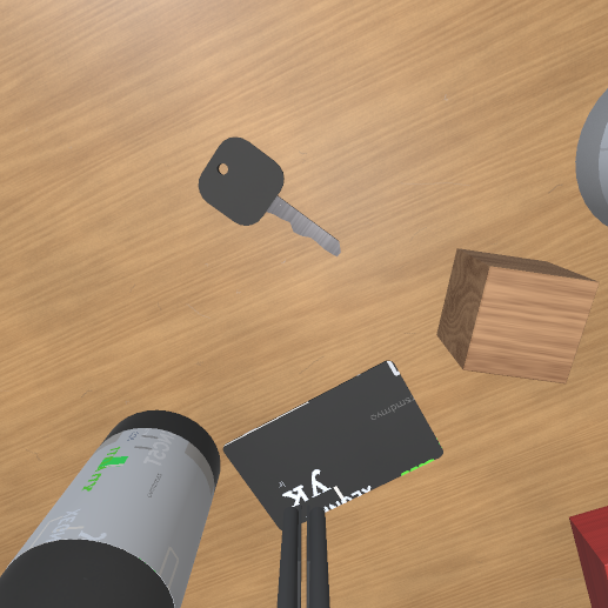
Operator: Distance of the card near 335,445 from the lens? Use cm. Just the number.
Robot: 20.9
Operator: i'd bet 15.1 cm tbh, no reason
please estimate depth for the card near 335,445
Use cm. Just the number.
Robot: 20.9
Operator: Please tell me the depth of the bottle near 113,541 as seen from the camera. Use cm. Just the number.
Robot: 13.6
